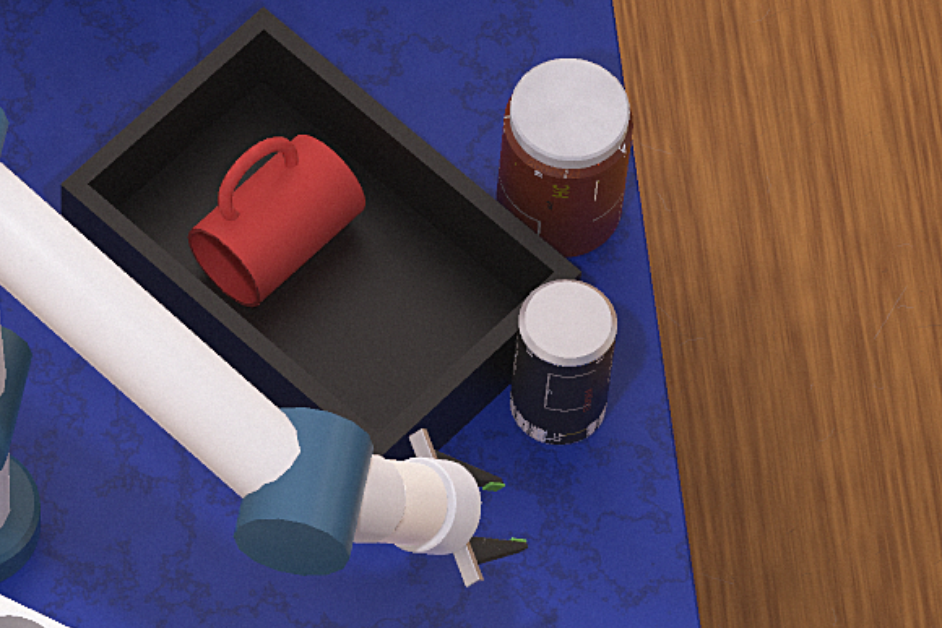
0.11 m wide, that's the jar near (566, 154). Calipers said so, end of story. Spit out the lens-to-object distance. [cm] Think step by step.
Physical size = 11.0 cm (given)
Opposite edges: (501, 149), (627, 165)
Apparent size = √((627 − 501)² + (165 − 149)²) = 127 px
Focal length ≈ 6630 px
Depth = focal length × physical size ÷ apparent size = 6630 × 11.0 ÷ 127 = 574.3 cm
